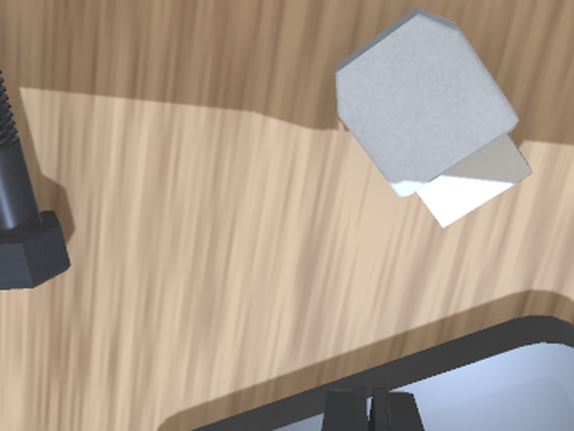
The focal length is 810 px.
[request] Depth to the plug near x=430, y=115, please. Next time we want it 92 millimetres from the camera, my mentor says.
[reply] 136 millimetres.
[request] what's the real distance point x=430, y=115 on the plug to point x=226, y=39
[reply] 39 millimetres.
